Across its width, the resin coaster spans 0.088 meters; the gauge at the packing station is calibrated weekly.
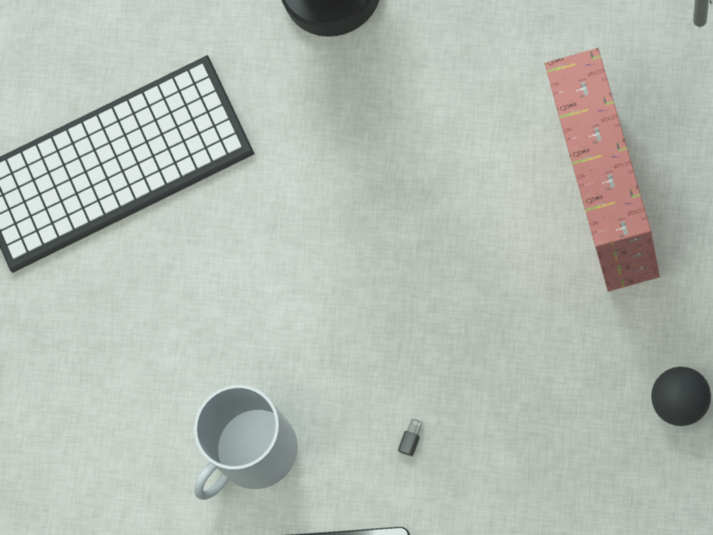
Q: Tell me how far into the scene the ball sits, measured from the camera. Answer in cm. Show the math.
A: Real size ~ 6.1 cm
Edges: (651, 396), (710, 396)
Size in pixels = 710 - 651 = 59 px
Focal length ~ 2500 px
Depth = focal length * real size / size in pixels = 2500 * 6.1 / 59 = 258.5 cm
